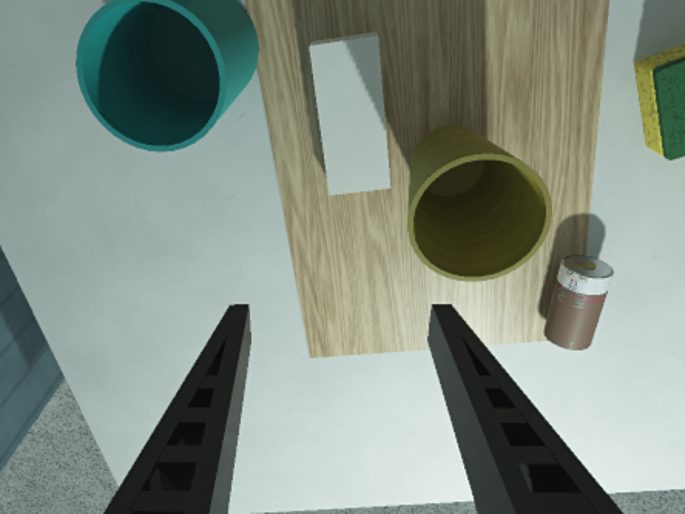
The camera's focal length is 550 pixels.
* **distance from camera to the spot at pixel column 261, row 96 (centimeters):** 35.9
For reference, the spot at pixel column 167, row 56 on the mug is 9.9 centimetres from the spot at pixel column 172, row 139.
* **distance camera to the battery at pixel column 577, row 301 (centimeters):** 39.3
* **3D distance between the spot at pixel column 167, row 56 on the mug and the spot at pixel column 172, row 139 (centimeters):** 9.9
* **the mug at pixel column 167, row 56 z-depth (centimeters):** 34.1
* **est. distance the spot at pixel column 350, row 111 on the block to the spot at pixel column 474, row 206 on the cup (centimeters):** 10.1
